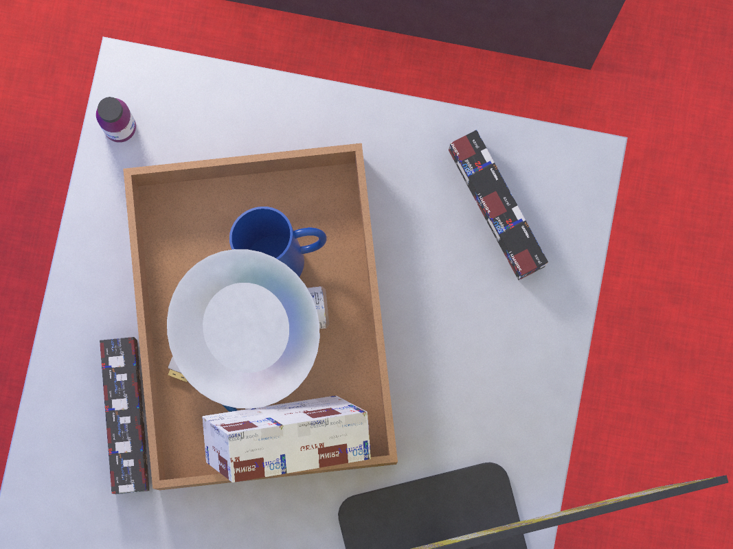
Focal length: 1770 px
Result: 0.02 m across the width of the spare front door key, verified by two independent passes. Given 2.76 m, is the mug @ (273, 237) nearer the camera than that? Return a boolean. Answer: true
